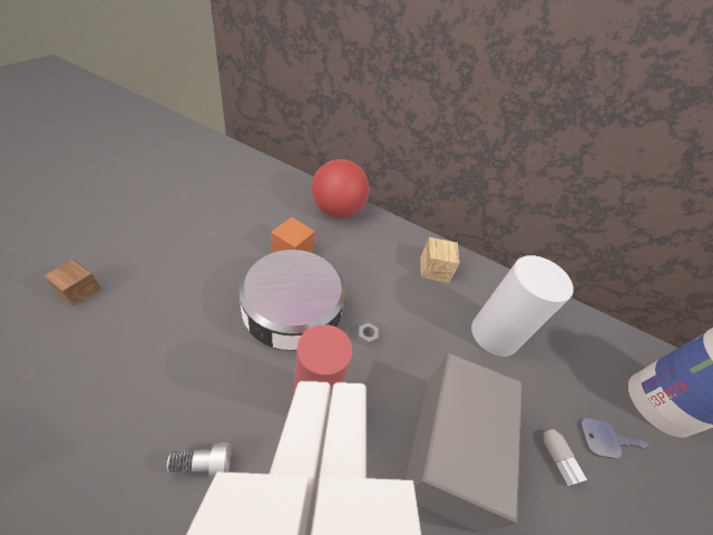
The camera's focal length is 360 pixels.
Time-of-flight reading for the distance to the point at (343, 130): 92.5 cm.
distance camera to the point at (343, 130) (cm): 92.5
